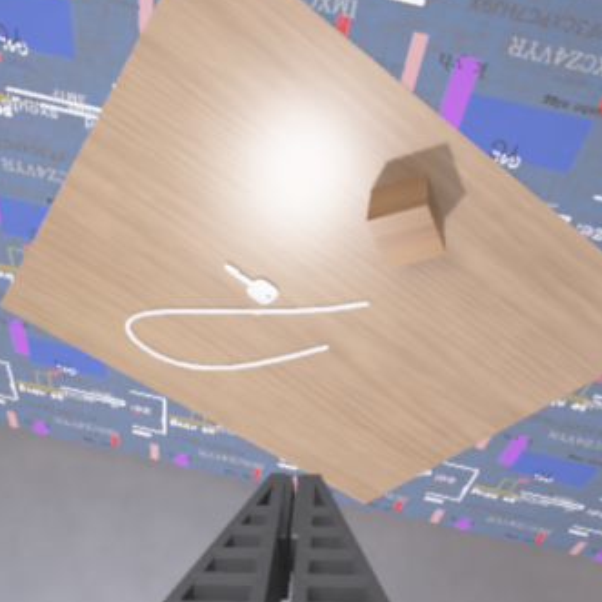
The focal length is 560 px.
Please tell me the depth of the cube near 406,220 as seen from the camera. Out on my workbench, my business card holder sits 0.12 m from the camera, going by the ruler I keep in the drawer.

The cube near 406,220 sits about 0.387 m away.

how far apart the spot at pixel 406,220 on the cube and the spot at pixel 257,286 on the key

Roughly 0.172 m.

